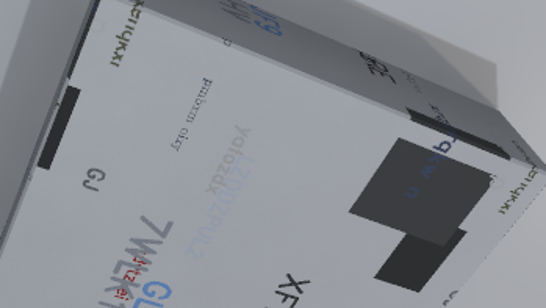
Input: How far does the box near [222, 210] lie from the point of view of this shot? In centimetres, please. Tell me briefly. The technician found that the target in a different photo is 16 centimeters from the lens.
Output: The depth is 18.1 centimeters.
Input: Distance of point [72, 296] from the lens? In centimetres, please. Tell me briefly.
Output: It's roughly 19 centimeters from the lens.
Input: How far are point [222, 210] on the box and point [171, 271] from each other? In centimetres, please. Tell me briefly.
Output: approx 2.5 centimeters
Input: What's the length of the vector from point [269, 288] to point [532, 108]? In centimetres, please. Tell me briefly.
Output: ~9.9 centimeters
